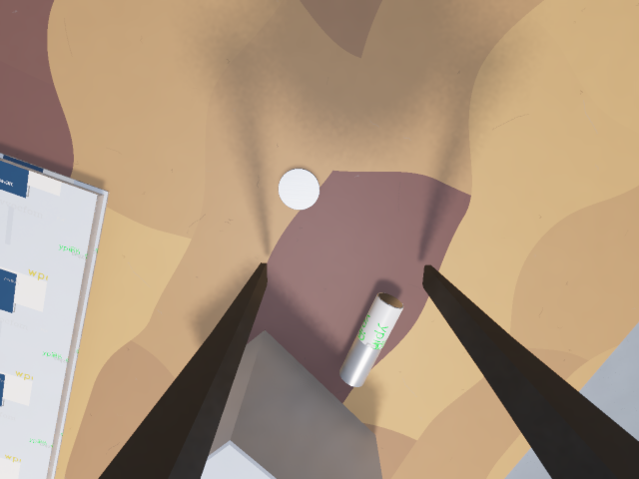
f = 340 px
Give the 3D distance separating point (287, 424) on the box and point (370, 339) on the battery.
5.4 centimetres

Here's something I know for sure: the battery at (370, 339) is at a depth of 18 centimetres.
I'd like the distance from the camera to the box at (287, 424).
15.6 centimetres

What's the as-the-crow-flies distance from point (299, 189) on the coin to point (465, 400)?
16.1 centimetres

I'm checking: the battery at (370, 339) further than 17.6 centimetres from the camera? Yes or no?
Yes

